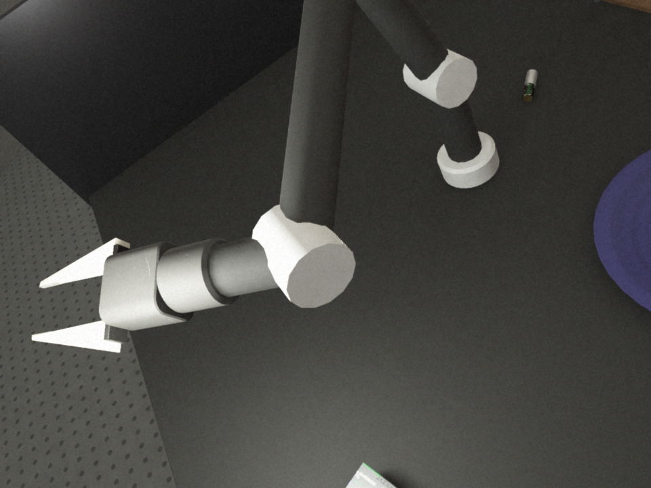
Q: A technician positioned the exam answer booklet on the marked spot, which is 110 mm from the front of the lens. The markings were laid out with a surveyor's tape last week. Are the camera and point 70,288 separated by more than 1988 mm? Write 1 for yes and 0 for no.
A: 1
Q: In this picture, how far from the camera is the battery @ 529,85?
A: 784 mm
